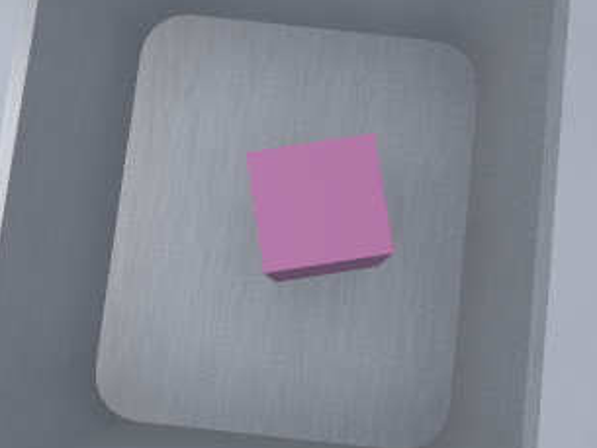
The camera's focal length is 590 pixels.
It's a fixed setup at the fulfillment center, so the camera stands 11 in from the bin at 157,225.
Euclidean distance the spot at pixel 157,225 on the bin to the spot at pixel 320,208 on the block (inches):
4
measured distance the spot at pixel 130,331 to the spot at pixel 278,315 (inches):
3
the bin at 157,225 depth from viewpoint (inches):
11
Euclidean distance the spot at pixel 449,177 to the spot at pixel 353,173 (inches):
3
